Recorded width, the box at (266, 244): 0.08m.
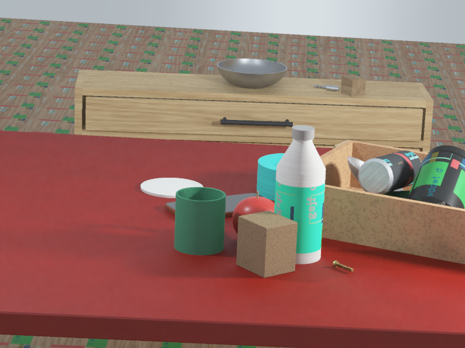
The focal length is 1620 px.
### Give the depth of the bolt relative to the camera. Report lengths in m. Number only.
2.2

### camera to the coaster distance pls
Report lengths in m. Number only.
2.5

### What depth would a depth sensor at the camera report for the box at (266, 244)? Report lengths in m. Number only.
2.13

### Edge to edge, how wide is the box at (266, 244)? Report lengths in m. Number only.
0.08

